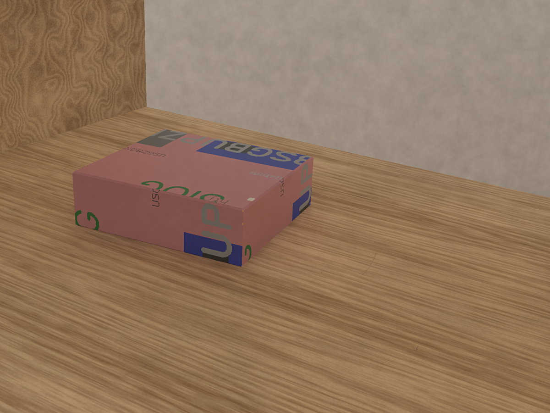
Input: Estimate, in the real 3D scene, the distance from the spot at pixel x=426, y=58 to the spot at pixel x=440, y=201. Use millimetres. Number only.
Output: 2714
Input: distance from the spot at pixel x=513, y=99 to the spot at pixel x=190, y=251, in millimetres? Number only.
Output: 2938
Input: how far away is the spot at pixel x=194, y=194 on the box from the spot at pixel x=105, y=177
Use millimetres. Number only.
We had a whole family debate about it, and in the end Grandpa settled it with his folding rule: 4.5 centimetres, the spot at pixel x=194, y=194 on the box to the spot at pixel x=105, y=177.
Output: 45
